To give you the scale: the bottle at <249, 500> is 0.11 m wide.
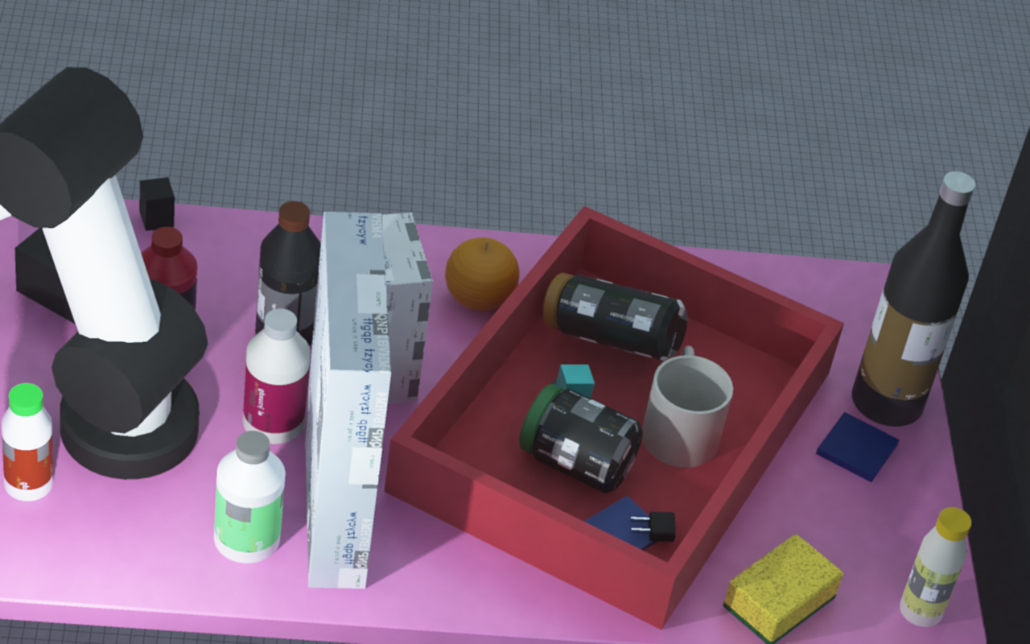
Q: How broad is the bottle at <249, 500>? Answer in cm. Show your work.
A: Physical size = 11.0 cm (as stated)
No estimate is needed, so the answer is 11.0 cm.
